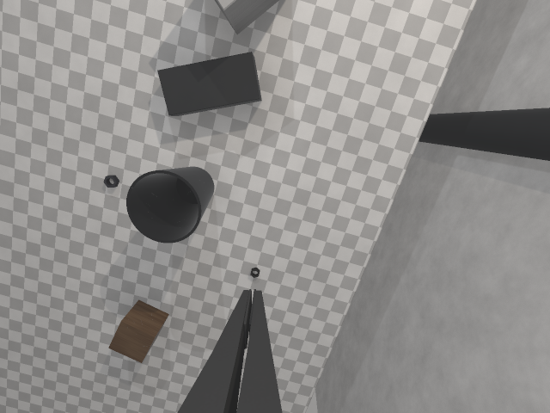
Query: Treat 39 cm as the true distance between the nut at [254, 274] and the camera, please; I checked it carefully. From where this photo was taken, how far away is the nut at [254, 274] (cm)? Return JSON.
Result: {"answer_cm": 39}
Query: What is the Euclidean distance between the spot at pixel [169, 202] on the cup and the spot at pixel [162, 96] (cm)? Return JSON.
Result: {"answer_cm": 12}
